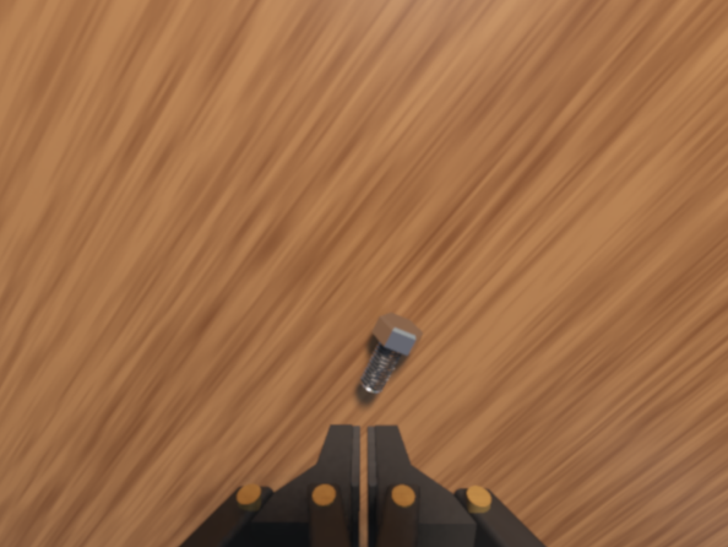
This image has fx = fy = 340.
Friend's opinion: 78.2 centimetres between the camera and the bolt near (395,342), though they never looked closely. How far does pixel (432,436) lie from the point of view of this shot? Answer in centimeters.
17.6 centimetres
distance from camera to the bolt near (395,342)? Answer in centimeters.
14 centimetres
